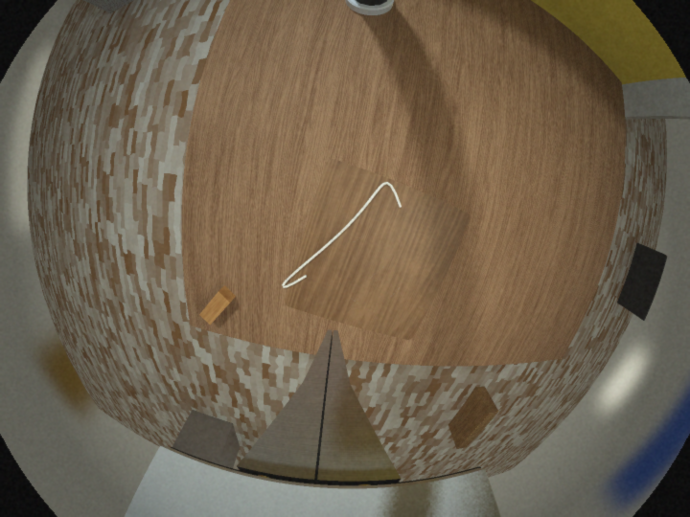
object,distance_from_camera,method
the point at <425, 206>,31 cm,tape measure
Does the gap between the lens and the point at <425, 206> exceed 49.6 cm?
No
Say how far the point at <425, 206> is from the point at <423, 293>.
13.1 cm
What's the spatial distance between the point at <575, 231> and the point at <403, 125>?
39.6 cm
